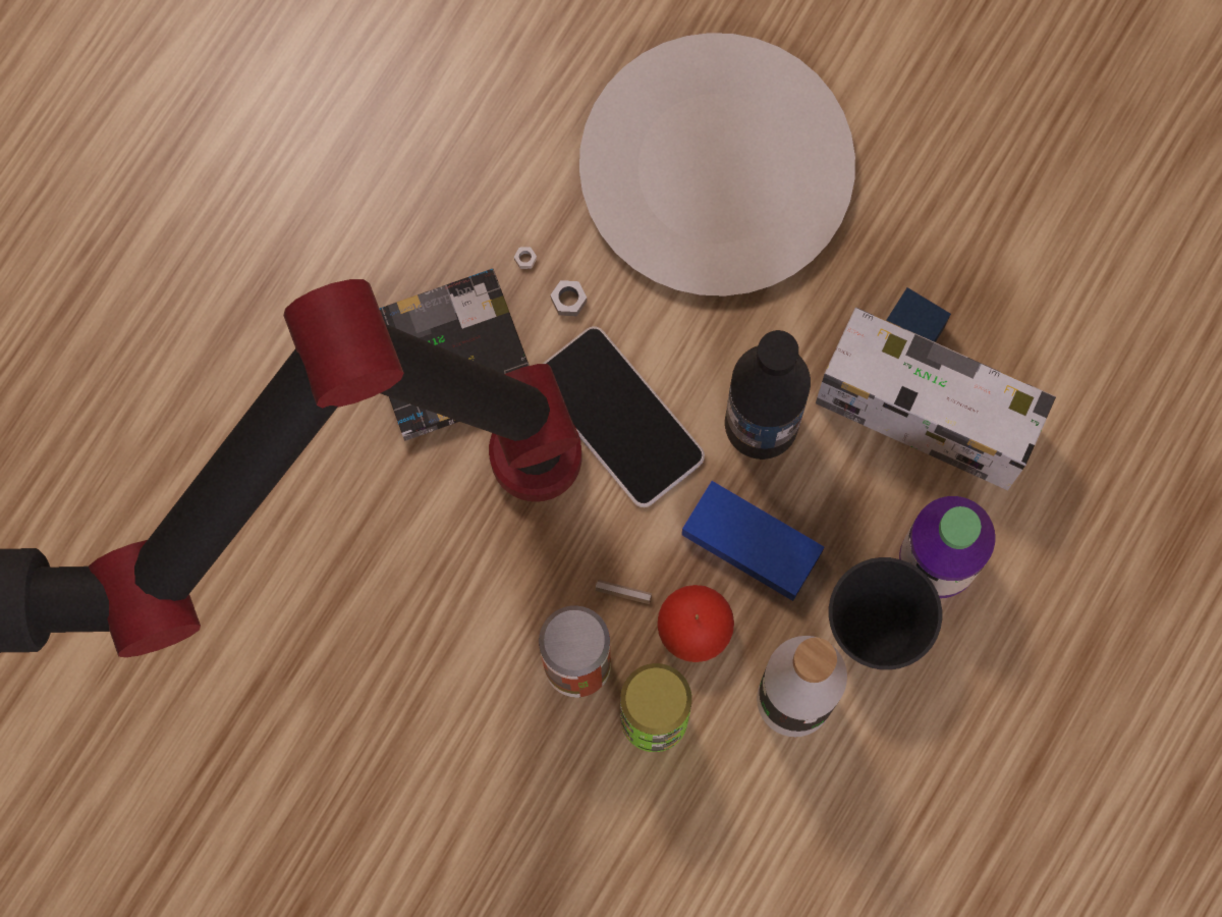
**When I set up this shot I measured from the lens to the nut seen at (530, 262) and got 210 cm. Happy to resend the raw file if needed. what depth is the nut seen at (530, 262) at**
210 cm

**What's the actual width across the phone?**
~7 cm

